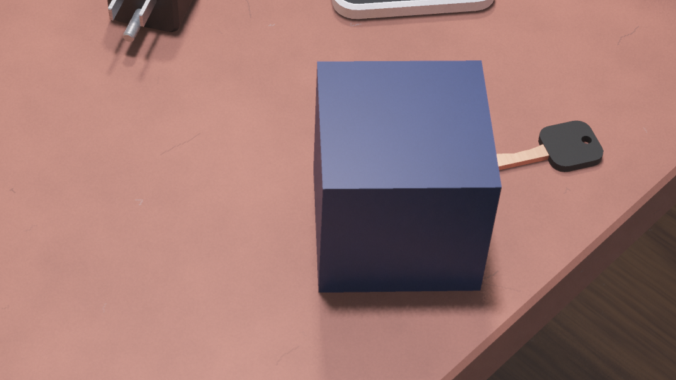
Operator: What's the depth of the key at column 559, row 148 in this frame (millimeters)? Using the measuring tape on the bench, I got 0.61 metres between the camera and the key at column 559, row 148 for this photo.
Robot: 610 mm
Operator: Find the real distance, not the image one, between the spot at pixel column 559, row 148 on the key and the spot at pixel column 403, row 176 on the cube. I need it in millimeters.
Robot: around 127 mm
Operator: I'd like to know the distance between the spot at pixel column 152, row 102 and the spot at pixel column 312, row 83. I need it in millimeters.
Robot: around 78 mm
